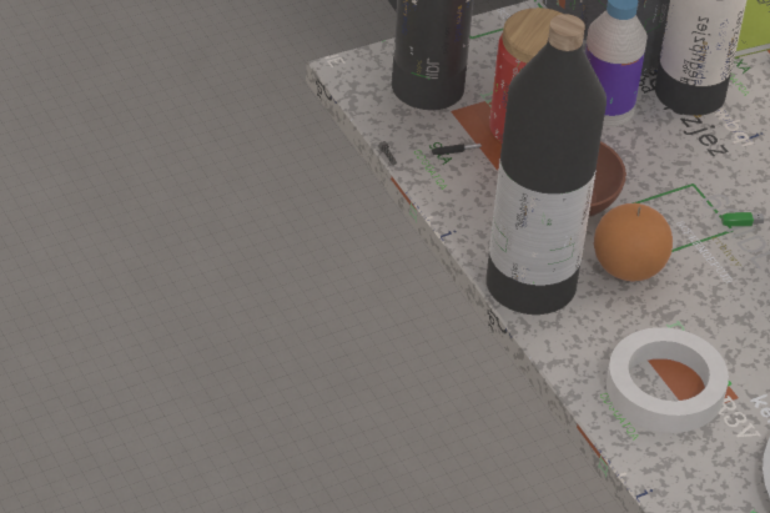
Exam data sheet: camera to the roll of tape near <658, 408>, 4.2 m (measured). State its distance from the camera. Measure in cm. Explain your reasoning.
Depth: about 420.0 cm (your figure)
So the depth is 420.0 cm.
